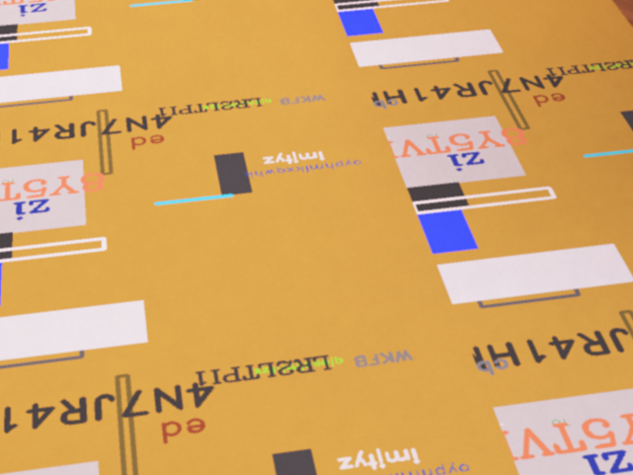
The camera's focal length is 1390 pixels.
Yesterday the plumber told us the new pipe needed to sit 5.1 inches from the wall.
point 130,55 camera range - 11 inches
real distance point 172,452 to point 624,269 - 3.1 inches
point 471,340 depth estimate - 8.1 inches
